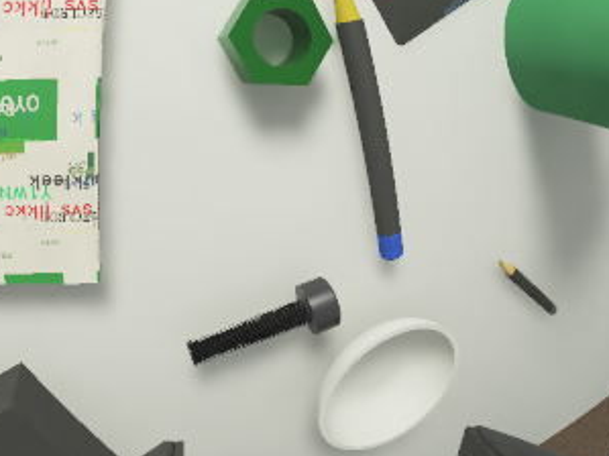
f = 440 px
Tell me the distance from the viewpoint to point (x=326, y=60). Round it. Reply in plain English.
The depth is 16 cm.
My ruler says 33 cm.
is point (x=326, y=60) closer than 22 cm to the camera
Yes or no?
No.
